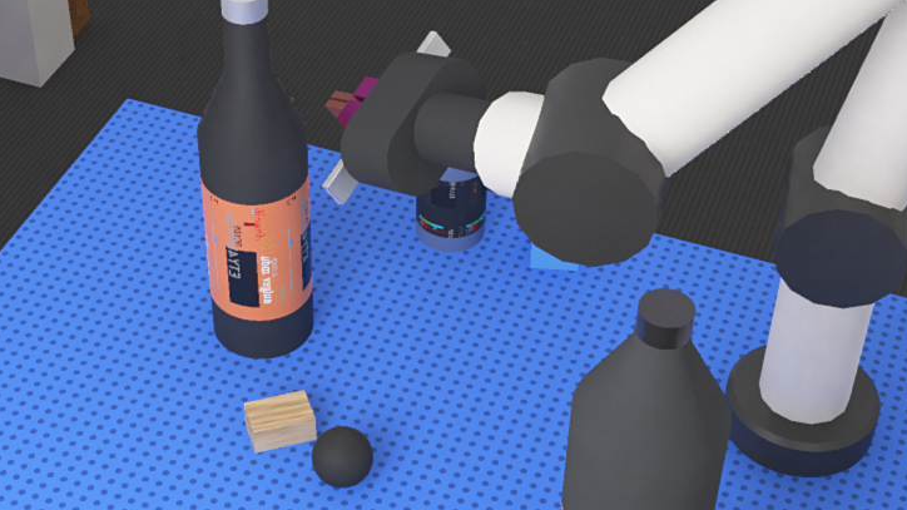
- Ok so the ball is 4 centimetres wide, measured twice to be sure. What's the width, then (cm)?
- 4 centimetres
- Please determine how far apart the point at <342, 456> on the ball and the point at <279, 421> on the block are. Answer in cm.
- 6 centimetres
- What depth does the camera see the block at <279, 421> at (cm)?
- 125 centimetres
